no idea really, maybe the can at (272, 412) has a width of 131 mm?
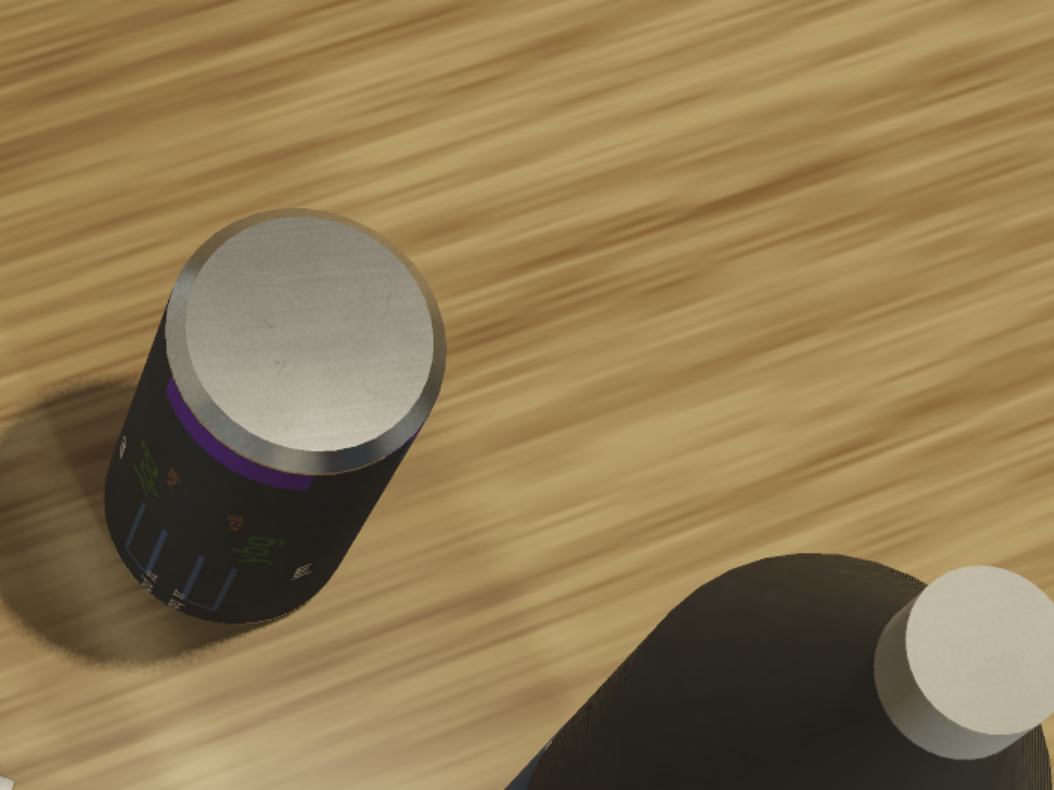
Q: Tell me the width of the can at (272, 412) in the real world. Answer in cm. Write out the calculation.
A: Depth ≈ 76.8 cm
Opposite edges: (149, 357), (391, 478)
Span in pixels = √((391 − 149)² + (478 − 357)²) = 271 px
Focal length ≈ 3300 px
Real span = depth × span in pixels / focal length = 76.8 × 271 / 3300 = 6.3 cm
